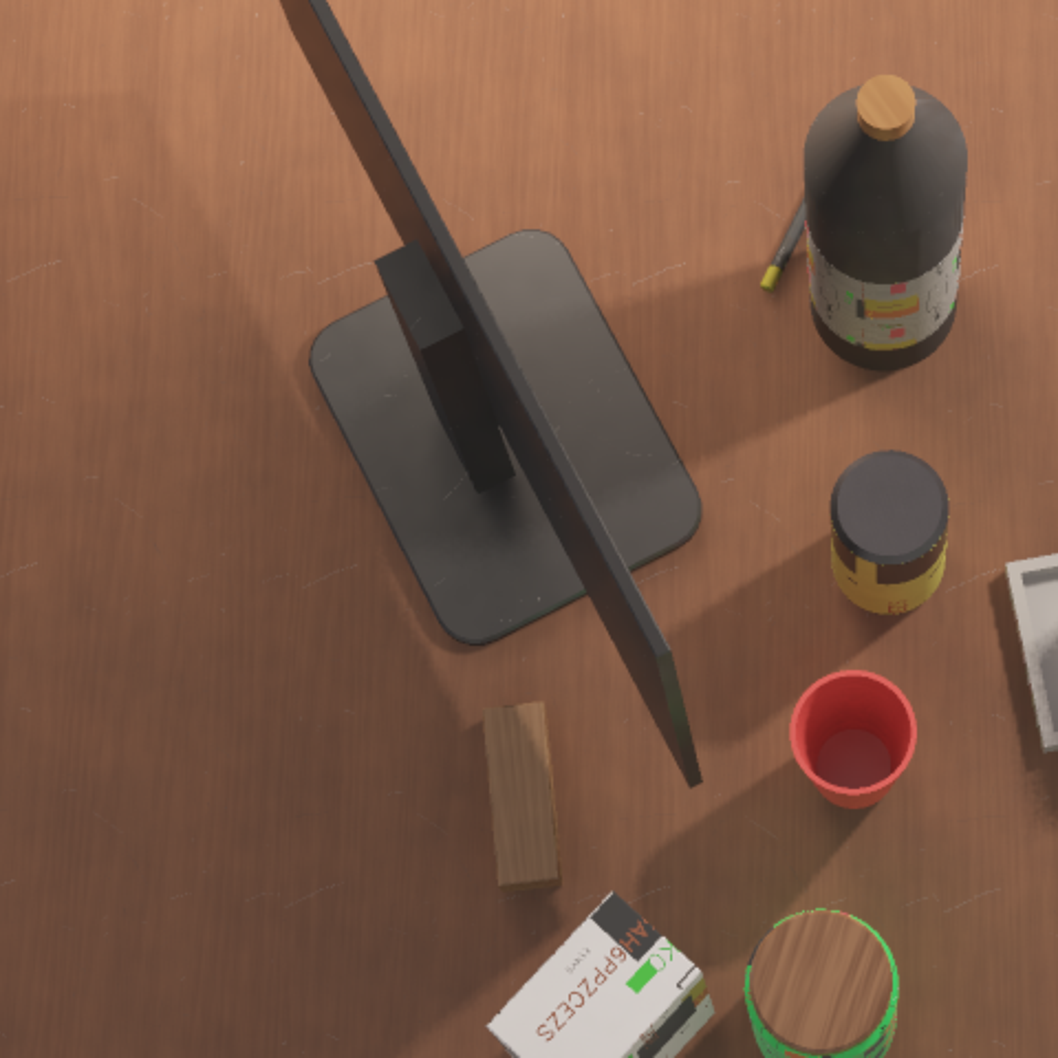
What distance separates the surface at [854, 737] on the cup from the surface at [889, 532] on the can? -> A string stretched from the surface at [854, 737] on the cup to the surface at [889, 532] on the can would measure 15 cm.
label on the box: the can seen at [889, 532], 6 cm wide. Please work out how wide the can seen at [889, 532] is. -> The width of the can seen at [889, 532] is 6 cm.
